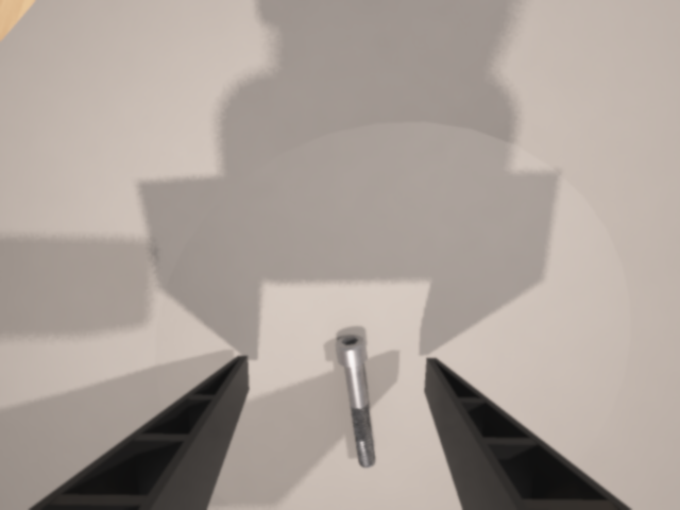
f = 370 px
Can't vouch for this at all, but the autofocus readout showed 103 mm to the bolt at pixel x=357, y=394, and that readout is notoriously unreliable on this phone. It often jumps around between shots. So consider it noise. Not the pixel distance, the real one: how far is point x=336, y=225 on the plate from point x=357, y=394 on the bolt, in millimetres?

Looks like 52 mm.

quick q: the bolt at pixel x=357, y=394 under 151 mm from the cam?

yes

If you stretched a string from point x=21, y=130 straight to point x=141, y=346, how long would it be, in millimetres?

About 65 mm.

